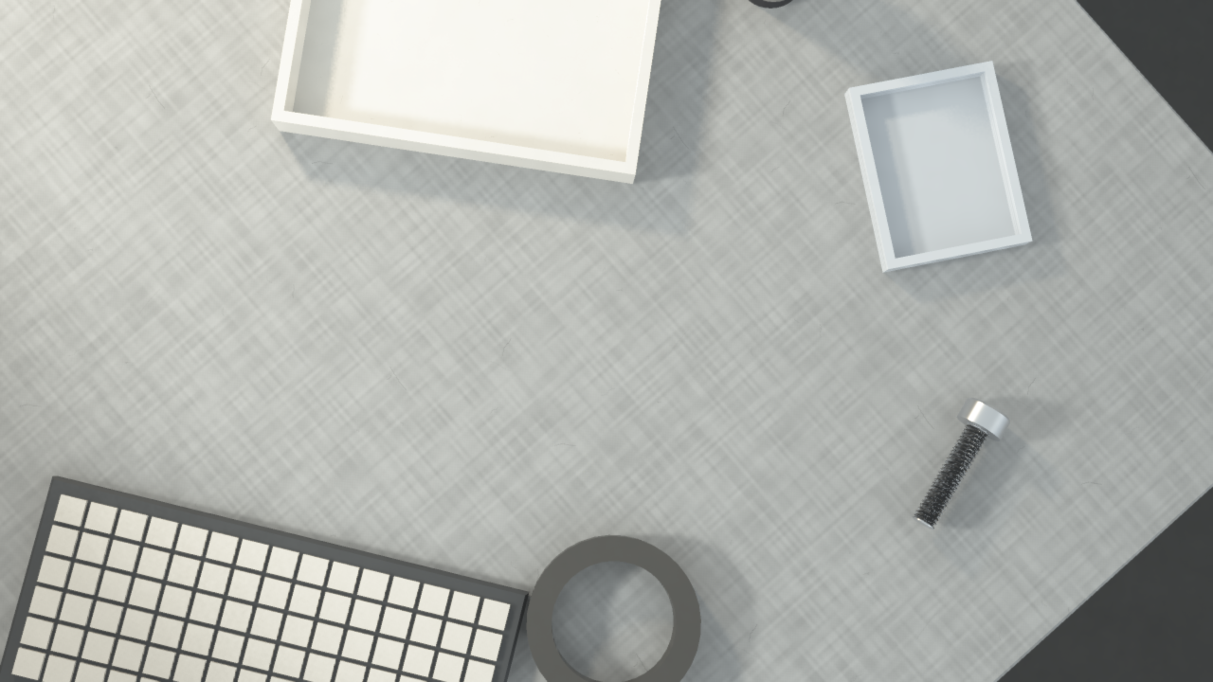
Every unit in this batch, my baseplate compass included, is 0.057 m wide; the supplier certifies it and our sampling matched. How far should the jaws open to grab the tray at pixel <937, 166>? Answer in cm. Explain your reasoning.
Depth ≈ 104.8 cm
Edges: (863, 182), (1011, 150)
Span in the image = √((1011 − 863)² + (182 − 150)²) = 151 px
Focal length ≈ 1660 px
Real span = depth × span in the image / focal length = 104.8 × 151 / 1660 = 9.5 cm
